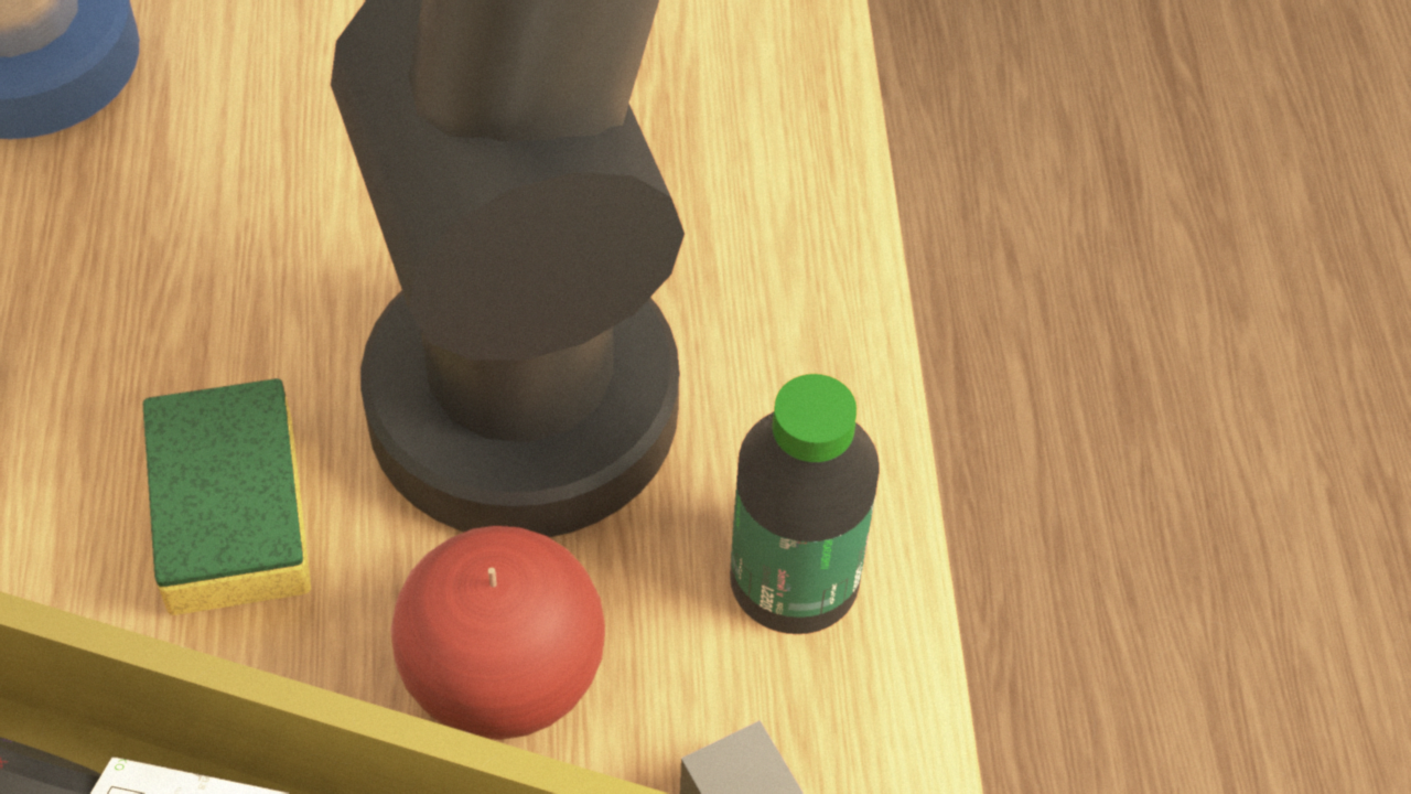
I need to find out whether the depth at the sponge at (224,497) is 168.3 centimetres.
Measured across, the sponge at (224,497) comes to 5.8 centimetres.
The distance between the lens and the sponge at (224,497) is 85.4 centimetres.
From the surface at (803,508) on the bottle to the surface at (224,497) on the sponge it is 23.7 centimetres.
